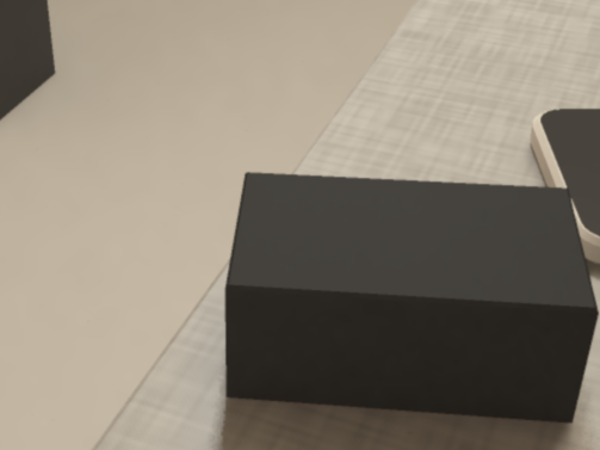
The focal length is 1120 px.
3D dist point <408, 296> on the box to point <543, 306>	1.1 inches
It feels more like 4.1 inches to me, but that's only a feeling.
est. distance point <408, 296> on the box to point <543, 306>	1.1 inches
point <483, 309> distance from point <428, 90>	5.9 inches
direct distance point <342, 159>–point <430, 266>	3.9 inches
